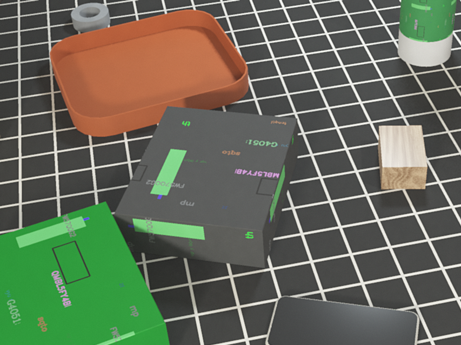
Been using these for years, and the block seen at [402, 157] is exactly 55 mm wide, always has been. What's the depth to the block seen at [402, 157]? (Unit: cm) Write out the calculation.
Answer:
True span: about 5.5 cm (your figure)
Edges: (379, 157), (425, 157)
Apparent span = 425 - 379 = 46 px
Focal length: about 890 px
Distance from the camera = focal length * true span / apparent span = 890 * 5.5 / 46 = 106.4 cm
